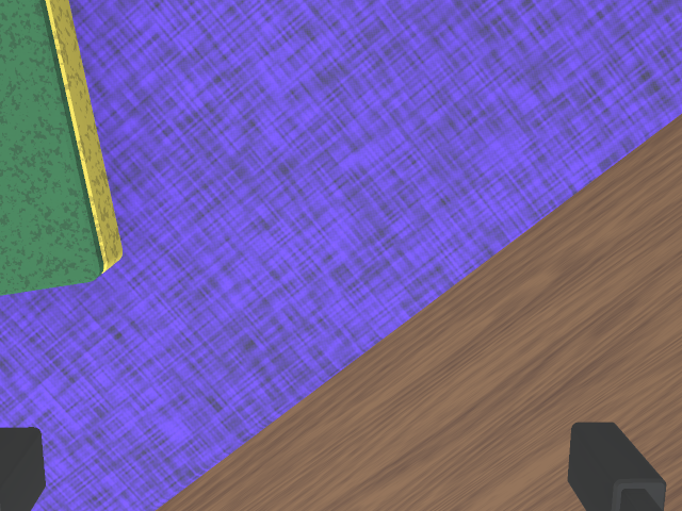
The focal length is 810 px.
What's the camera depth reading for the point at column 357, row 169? 9.2 inches
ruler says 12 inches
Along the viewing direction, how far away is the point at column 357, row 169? 12 inches
